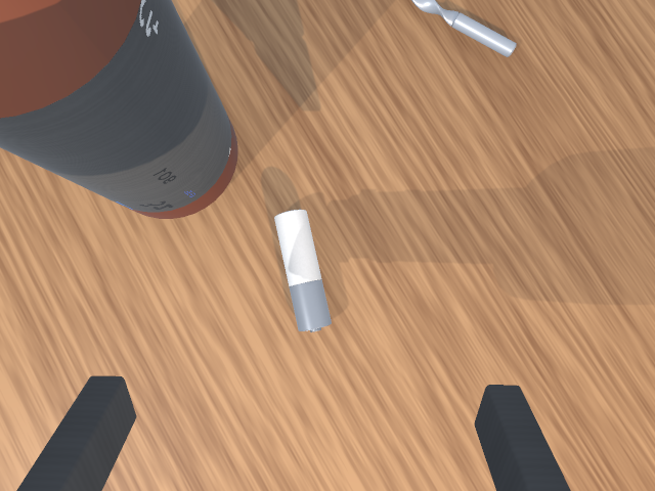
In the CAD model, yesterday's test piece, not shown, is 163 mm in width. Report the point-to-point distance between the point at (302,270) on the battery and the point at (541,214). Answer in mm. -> Approx. 113 mm
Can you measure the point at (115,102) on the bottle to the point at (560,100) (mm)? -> Approx. 193 mm
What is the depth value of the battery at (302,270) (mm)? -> Approx. 170 mm
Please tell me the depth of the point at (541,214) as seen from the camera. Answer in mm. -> Approx. 190 mm
